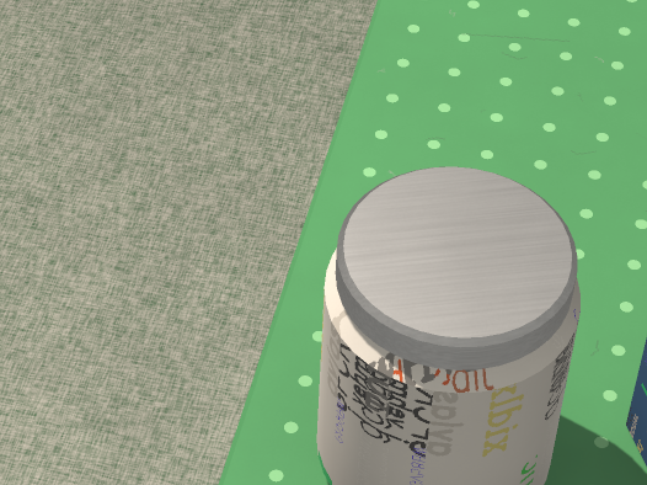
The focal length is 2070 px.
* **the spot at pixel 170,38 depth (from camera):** 213 centimetres
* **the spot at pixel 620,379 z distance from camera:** 74 centimetres
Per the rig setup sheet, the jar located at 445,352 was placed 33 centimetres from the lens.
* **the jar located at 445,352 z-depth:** 33 centimetres
